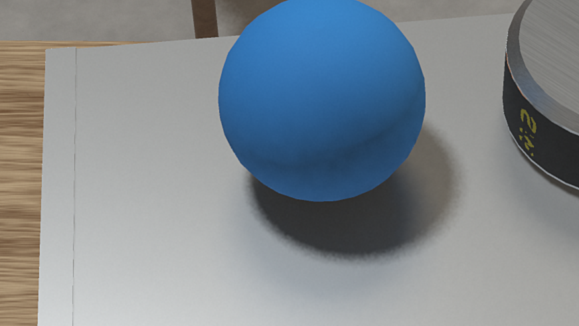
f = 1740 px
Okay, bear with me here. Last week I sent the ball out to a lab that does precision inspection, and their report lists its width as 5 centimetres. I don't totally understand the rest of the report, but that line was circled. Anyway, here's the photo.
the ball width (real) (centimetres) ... 5
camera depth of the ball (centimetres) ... 41
